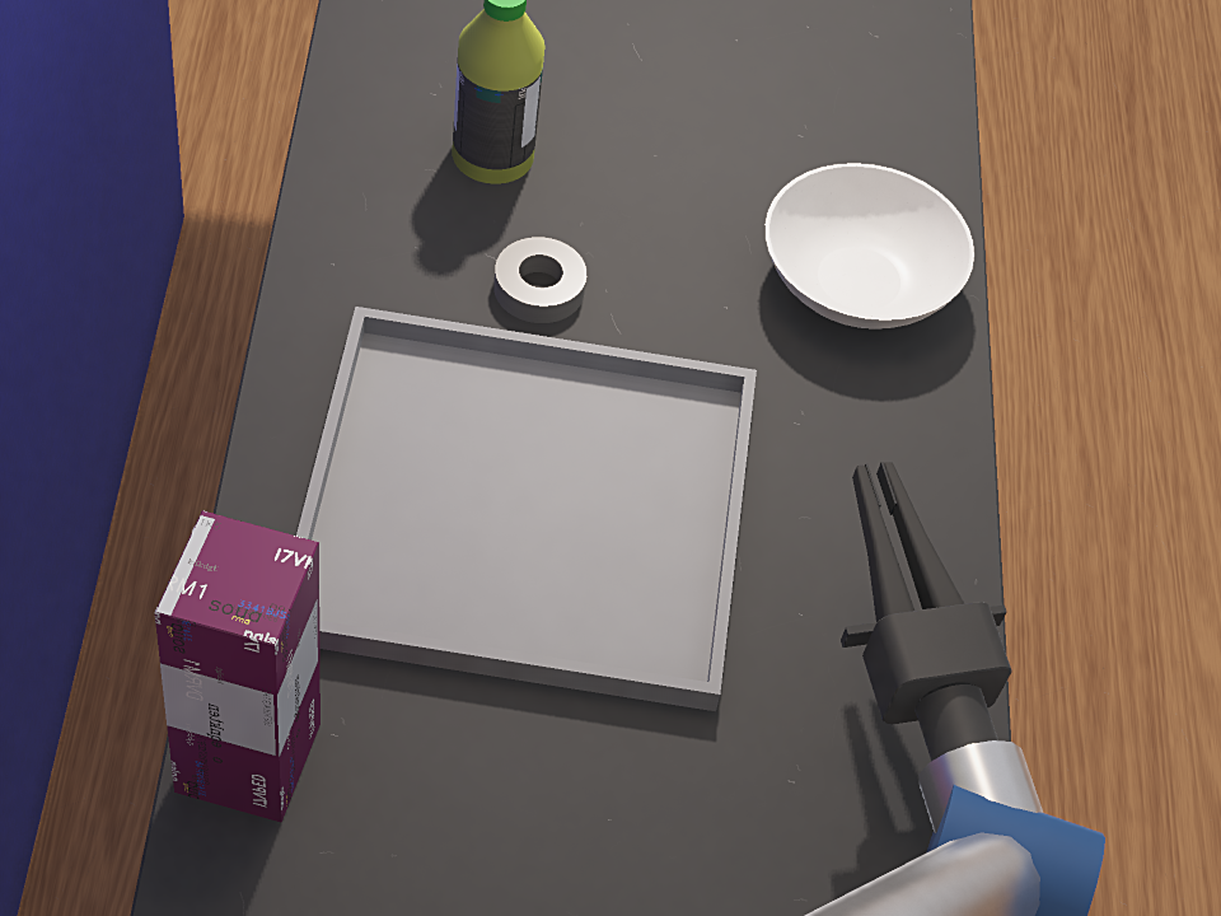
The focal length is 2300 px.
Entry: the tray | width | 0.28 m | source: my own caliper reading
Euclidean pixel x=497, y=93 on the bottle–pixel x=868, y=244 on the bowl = 0.29 m.
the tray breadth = 0.28 m.
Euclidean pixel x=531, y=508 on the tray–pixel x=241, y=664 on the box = 0.33 m.
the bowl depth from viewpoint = 1.69 m.
